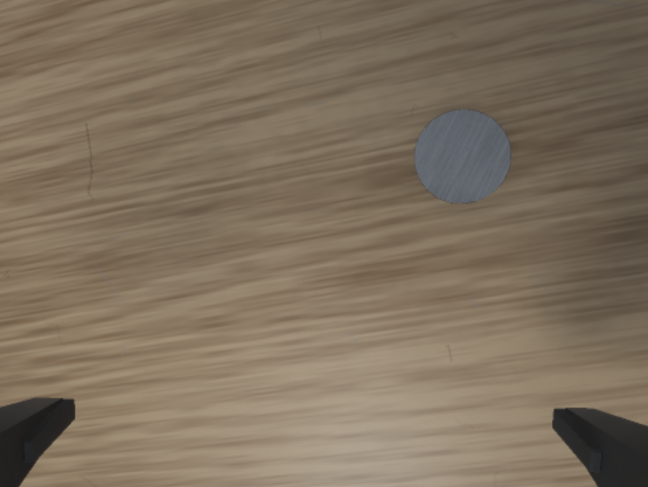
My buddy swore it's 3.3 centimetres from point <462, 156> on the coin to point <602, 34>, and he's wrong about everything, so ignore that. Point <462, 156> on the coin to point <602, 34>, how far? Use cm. Just about 4.7 centimetres.
